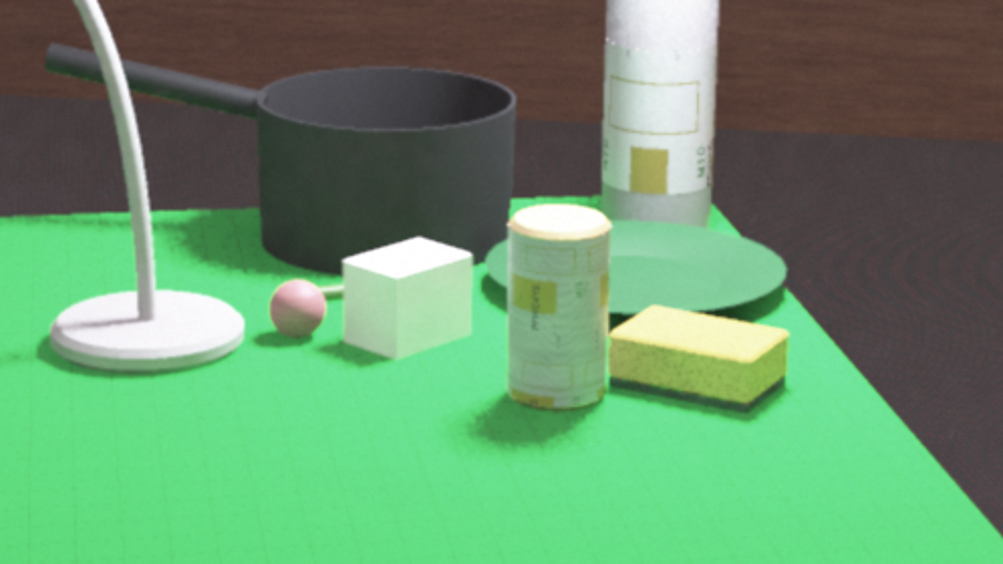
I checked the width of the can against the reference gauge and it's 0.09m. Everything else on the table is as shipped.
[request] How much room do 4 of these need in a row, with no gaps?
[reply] 0.36m
